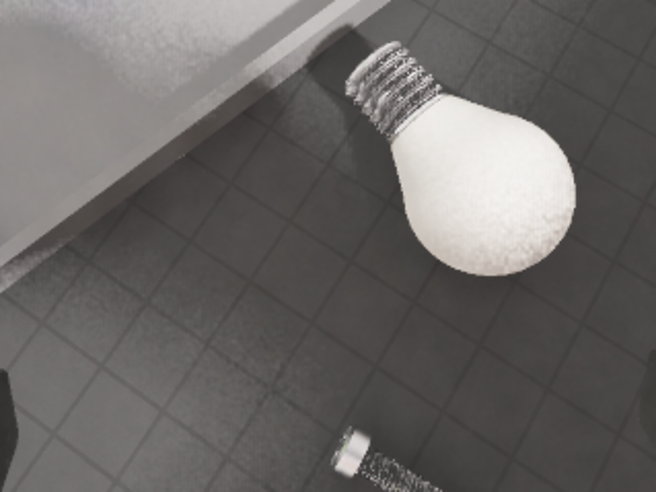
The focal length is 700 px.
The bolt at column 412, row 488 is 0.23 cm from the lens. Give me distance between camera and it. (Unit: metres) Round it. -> About 0.23 meters, going by the photo. Is 0.23 cm a typo?
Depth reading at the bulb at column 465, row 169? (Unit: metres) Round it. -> Around 0.21 meters.
